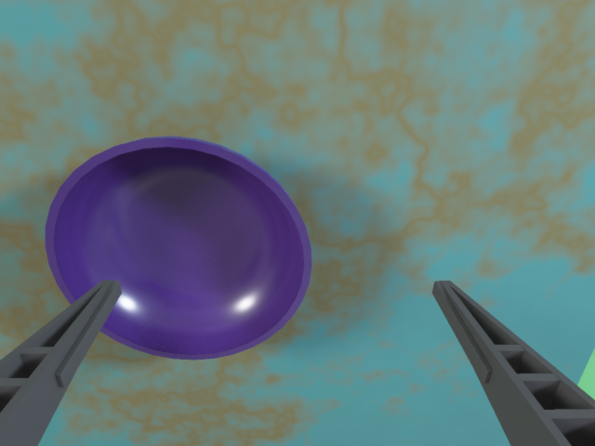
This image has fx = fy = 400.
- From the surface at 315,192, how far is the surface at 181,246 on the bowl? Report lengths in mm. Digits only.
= 62
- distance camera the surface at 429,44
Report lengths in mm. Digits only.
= 145
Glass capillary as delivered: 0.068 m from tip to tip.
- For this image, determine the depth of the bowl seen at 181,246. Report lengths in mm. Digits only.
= 175
